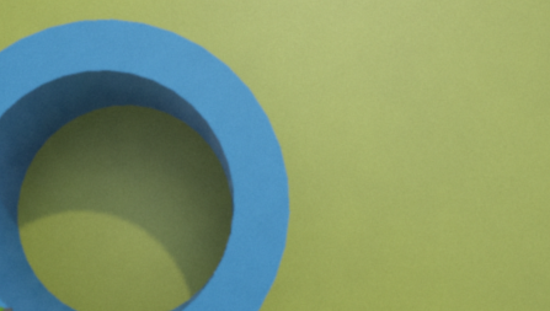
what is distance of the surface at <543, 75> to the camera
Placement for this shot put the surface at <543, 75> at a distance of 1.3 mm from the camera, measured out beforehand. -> It looks closer to 246 mm, so I'd double-check that 1.3 mm.
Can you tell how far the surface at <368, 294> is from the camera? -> 231 mm.
